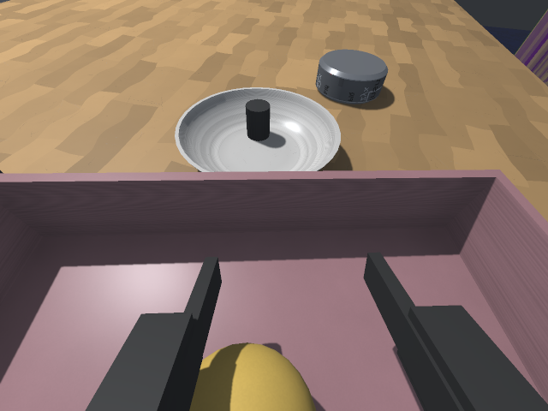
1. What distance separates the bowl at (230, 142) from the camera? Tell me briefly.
Its depth is about 24.2 cm.
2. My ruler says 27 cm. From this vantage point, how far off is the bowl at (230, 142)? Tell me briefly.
The depth is 27 cm.
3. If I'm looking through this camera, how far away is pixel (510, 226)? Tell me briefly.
It's 15.4 cm away.
